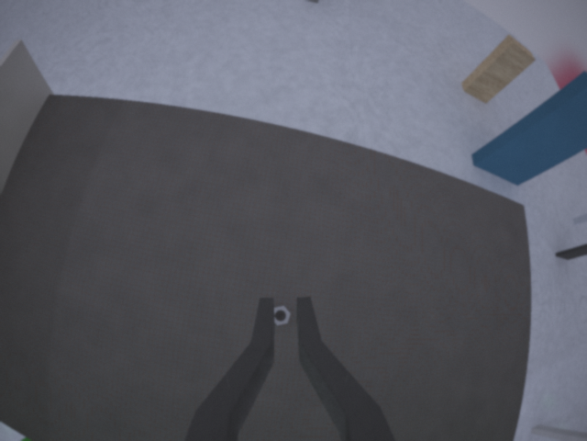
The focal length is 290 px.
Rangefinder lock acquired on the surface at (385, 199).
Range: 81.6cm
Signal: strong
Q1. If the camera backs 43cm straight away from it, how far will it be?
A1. That would be 124.6cm.

